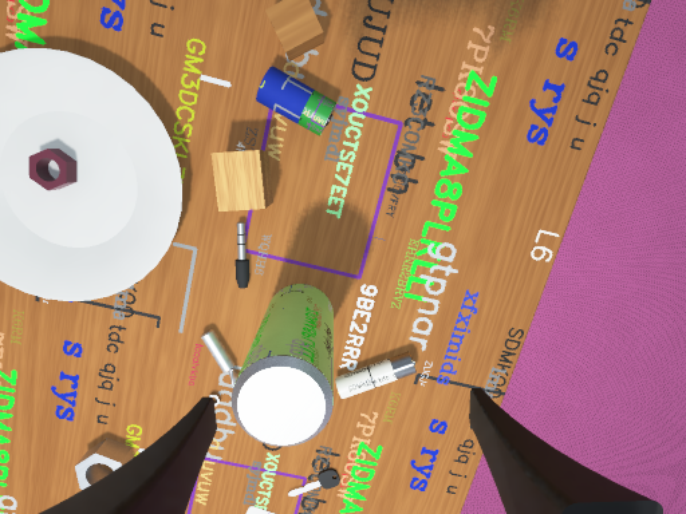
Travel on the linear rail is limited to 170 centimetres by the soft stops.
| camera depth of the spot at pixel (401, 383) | 36.7 centimetres |
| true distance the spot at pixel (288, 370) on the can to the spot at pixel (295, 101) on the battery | 17.7 centimetres |
